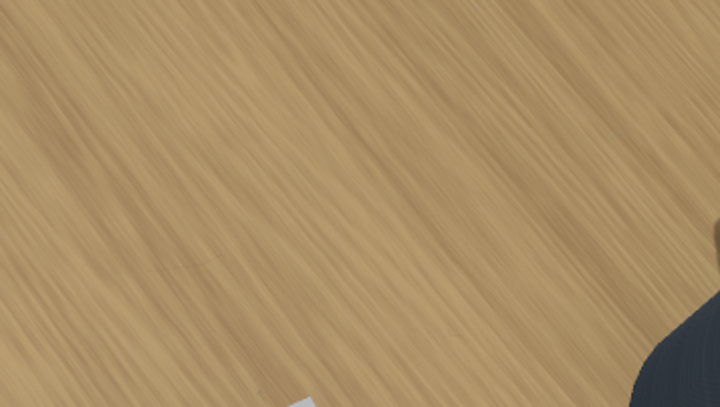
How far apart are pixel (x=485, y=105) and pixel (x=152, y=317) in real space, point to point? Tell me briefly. Estimated: 10.5 centimeters.
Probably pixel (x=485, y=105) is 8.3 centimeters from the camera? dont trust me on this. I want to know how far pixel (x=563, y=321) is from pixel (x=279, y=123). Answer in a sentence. It comes to 8 centimeters.
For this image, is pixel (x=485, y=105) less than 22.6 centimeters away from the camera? no
